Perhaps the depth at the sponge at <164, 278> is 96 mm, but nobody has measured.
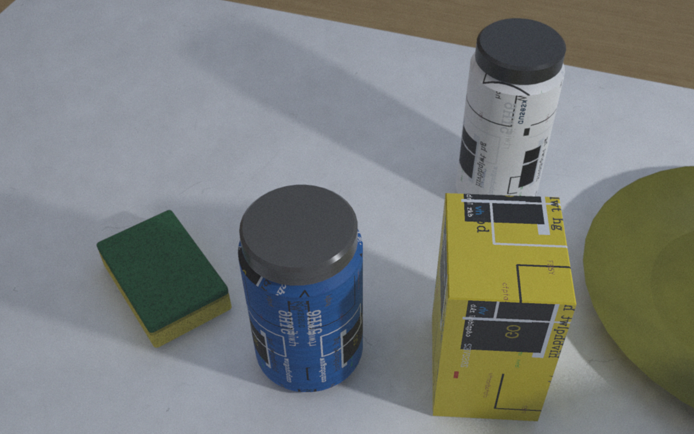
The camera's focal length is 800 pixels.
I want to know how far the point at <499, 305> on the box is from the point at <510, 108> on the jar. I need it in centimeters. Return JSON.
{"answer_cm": 17}
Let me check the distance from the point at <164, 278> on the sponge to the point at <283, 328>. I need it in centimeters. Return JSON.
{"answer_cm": 12.9}
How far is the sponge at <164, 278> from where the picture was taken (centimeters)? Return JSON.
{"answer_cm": 54.7}
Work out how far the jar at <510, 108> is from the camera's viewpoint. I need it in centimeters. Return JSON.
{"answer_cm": 53}
